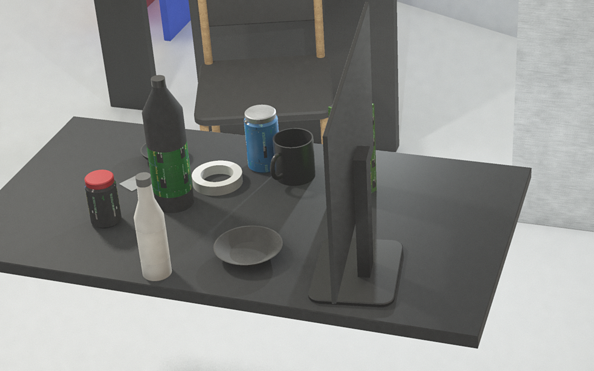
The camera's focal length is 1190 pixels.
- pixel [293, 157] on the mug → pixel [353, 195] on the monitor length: 1.4 feet.
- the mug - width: 0.3 feet.
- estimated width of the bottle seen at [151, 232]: 0.2 feet.
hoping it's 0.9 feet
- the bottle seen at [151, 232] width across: 0.2 feet.
